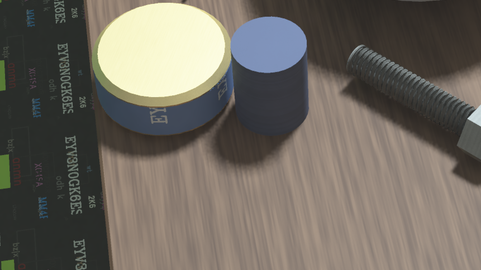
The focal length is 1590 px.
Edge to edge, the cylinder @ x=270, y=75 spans 4.3 cm.
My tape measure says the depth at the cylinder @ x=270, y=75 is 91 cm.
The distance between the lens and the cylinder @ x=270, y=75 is 91 cm.
